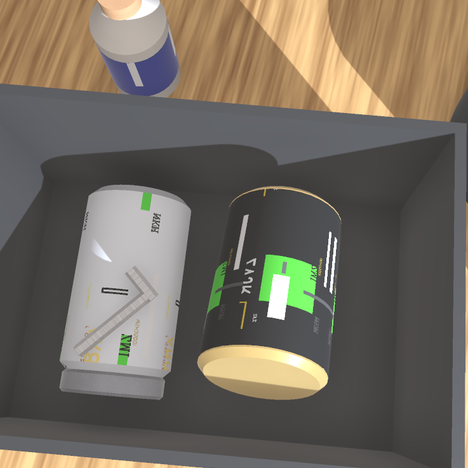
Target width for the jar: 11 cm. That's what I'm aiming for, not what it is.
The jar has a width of 7.4 cm.
